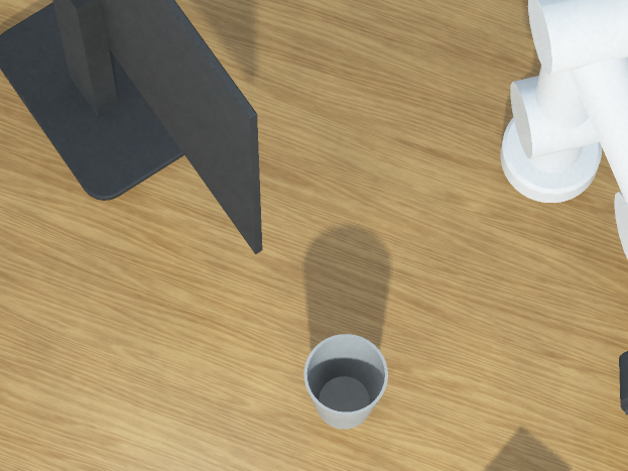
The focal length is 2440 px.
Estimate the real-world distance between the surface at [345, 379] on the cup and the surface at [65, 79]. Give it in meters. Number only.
0.43

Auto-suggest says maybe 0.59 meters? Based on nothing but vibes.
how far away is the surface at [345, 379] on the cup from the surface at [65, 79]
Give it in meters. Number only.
0.43

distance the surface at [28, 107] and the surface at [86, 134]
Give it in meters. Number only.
0.07

